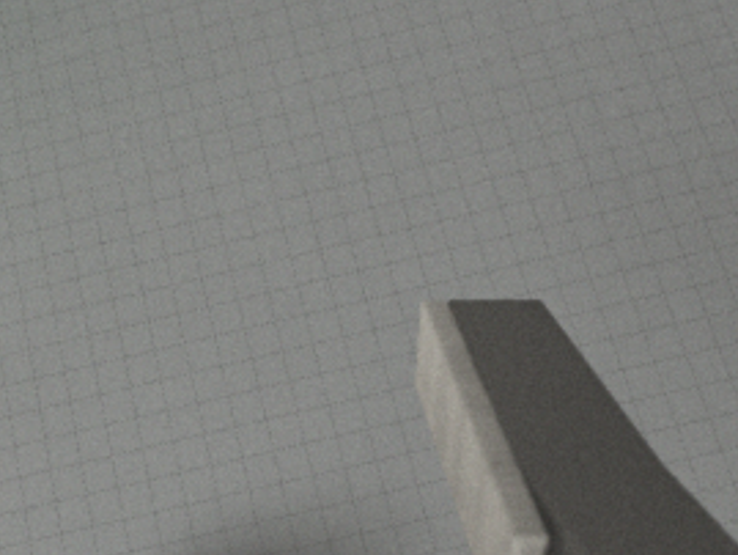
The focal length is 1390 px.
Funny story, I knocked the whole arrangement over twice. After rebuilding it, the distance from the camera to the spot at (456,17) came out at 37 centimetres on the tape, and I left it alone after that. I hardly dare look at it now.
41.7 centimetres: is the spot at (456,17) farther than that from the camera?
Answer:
no
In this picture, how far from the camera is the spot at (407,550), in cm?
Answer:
33 centimetres
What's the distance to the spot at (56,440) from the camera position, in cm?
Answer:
33.6 centimetres
